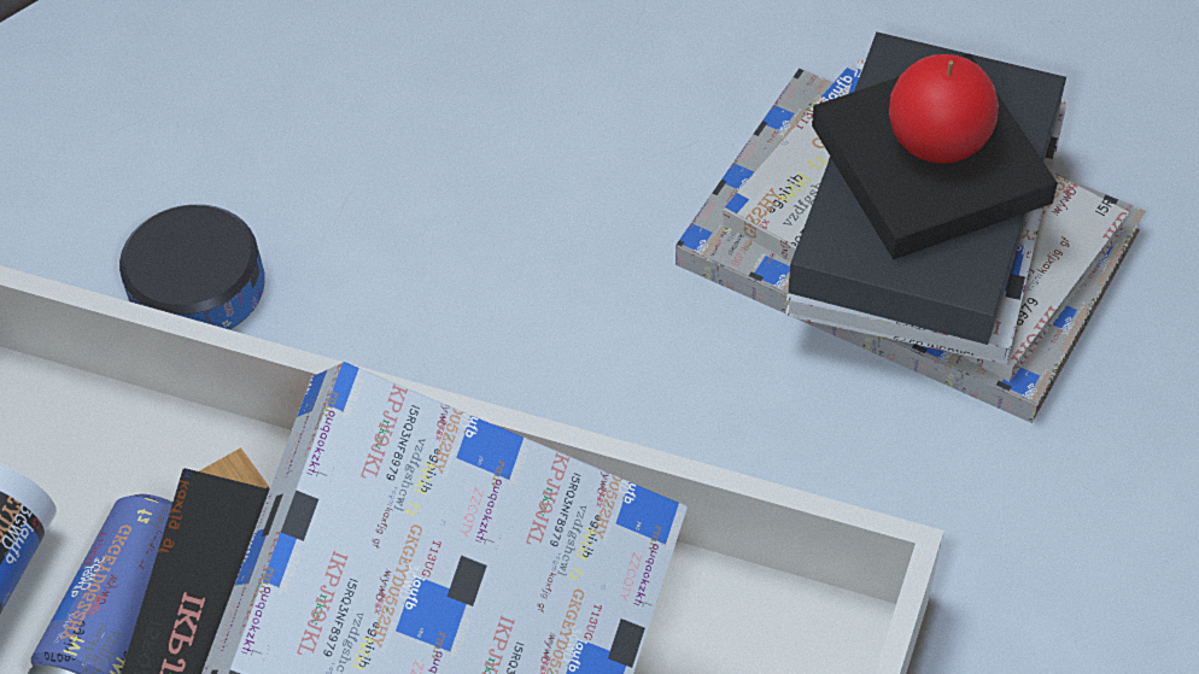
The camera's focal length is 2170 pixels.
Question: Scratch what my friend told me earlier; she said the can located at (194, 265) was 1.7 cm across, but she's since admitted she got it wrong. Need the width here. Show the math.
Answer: Distance from the camera ≈ 133.7 cm
Edges: (126, 241), (265, 280)
Apparent size = √((265 - 126)² + (280 - 241)²) = 144 px
Actual size = distance from the camera · apparent size / focal length = 133.7 · 144 / 2170 = 8.9 cm
